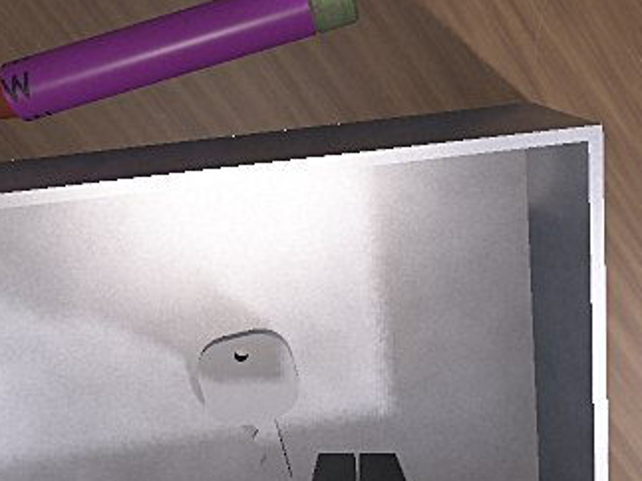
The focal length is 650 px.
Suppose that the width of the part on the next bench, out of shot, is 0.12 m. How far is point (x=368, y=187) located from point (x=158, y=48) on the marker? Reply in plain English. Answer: I'd say 0.067 m.
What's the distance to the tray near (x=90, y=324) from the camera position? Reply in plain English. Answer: Close to 0.191 m.
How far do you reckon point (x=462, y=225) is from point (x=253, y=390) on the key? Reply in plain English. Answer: ~0.078 m
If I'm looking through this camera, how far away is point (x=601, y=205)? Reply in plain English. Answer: It's roughly 0.141 m from the lens.
